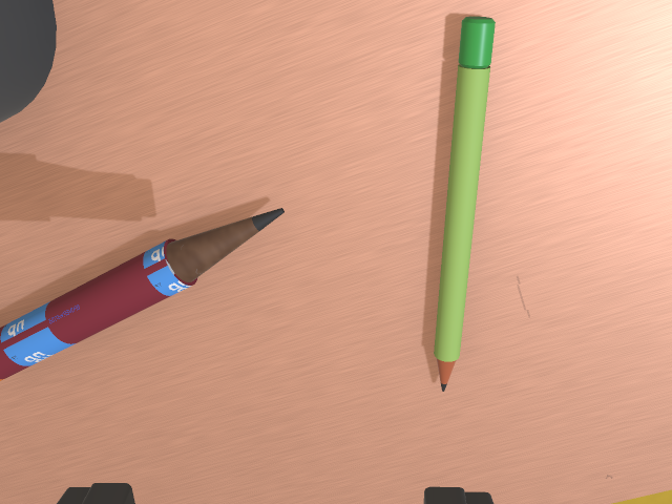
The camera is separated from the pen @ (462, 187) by 21 centimeters.
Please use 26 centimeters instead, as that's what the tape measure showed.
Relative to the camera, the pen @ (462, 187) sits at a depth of 26 centimeters.
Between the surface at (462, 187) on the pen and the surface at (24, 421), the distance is 27 centimeters.
